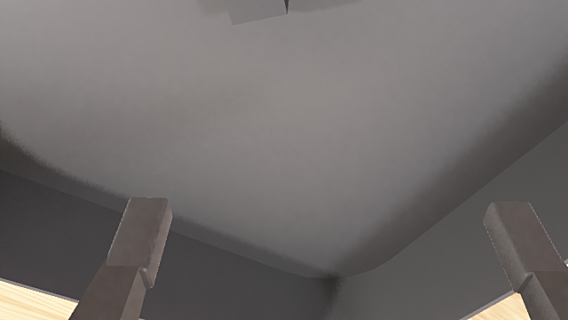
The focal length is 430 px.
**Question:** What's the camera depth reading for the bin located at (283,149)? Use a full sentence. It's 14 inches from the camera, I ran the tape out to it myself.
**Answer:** Measured from the camera, the bin located at (283,149) is 14 inches away.

